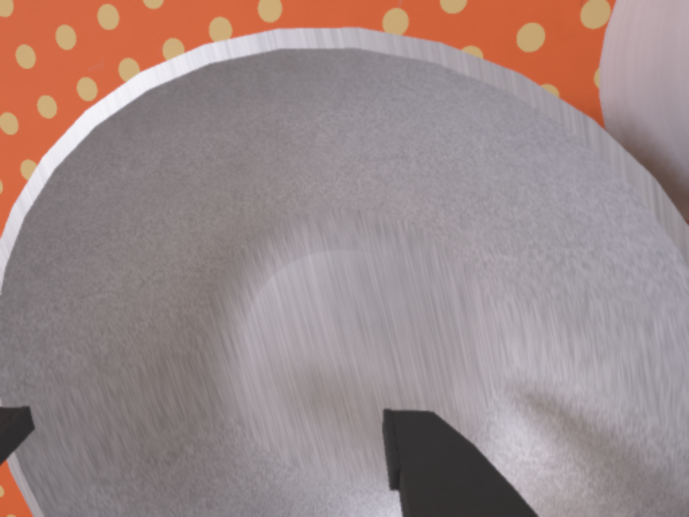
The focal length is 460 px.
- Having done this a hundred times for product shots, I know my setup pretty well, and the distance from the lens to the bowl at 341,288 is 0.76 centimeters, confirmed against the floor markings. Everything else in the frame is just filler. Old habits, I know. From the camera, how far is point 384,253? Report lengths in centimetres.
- Somewhere near 12.1 centimeters.
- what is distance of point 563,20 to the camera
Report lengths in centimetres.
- Point 563,20 sits about 10.5 centimeters away.
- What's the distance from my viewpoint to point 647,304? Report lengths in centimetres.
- It's roughly 8.7 centimeters from the lens.
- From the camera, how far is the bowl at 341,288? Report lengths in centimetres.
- Roughly 12.5 centimeters. The 0.76 centimeters figure must have the wrong number or unit.
